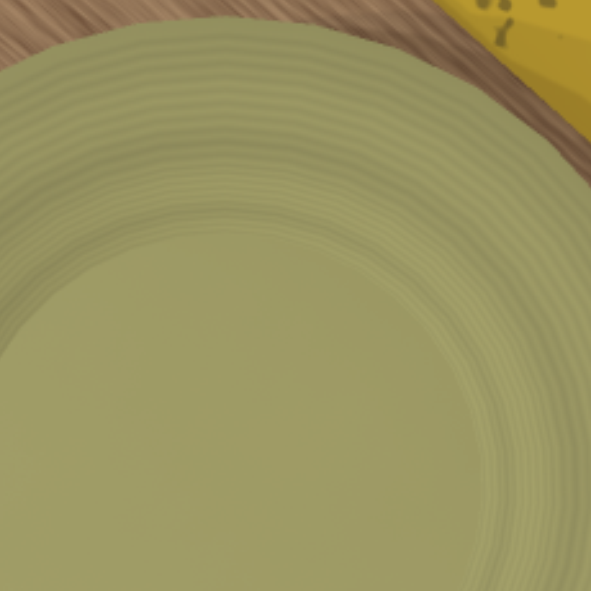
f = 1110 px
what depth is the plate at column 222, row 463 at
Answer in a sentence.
The distance between the lens and the plate at column 222, row 463 is 25.7 cm.
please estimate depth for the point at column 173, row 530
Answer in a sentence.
In camera coordinates, the point at column 173, row 530 has a depth of 25.8 cm.
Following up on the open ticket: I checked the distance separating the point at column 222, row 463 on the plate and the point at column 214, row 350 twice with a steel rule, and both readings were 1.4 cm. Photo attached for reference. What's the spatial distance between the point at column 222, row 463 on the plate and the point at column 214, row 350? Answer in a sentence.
Going straight from the point at column 222, row 463 on the plate to the point at column 214, row 350 covers 1.4 cm.
